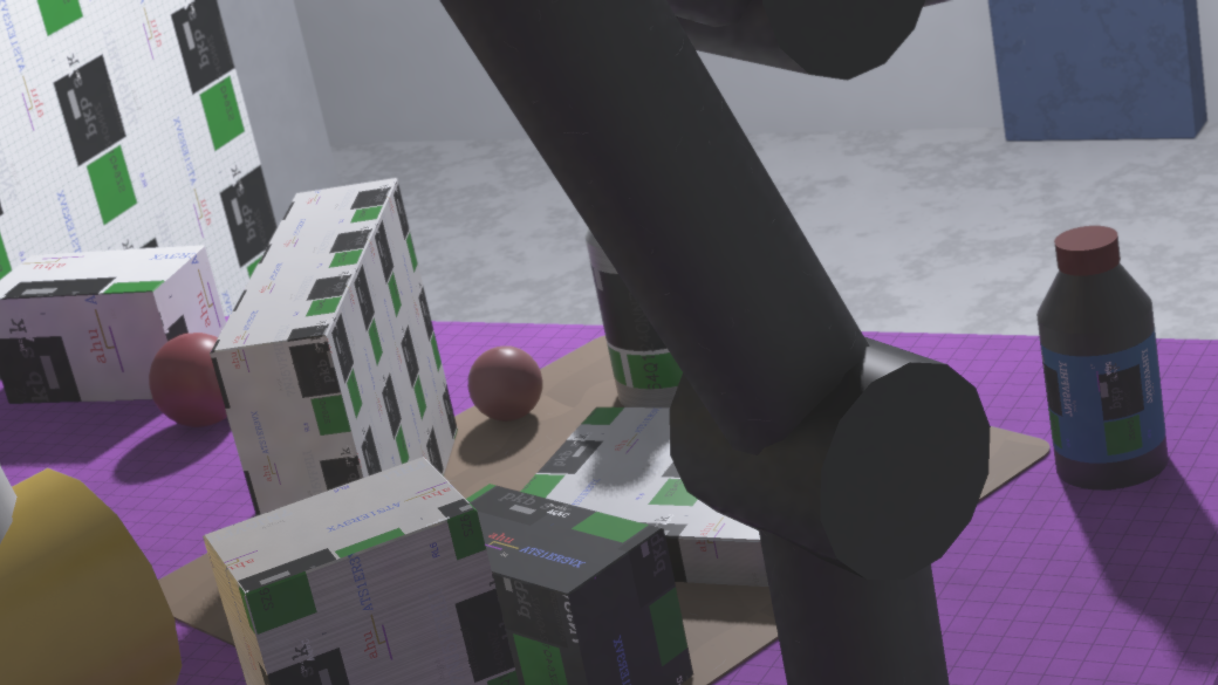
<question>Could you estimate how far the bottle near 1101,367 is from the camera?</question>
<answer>47 in</answer>
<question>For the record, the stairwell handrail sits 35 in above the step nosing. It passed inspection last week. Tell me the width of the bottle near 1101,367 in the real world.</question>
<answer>2 in</answer>
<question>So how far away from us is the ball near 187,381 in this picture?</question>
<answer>58 in</answer>
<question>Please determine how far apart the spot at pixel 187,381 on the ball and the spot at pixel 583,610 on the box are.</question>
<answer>19 in</answer>
